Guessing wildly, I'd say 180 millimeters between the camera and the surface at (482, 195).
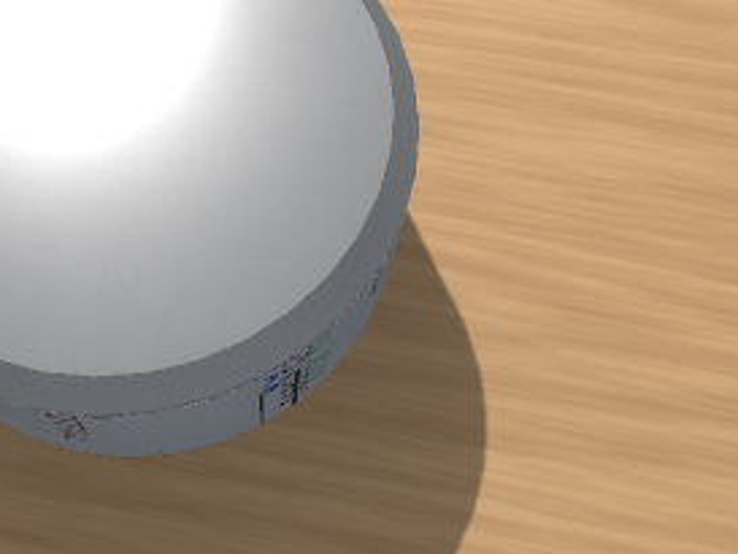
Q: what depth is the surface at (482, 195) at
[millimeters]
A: 168 millimeters
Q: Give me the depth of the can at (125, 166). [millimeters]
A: 125 millimeters
